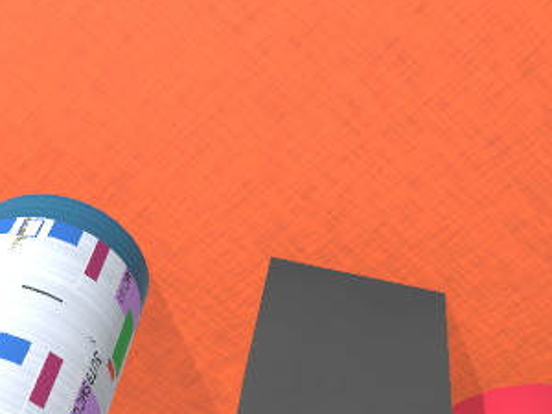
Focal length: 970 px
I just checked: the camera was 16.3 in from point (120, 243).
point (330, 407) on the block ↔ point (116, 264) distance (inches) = 4.4
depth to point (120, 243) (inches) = 16.3
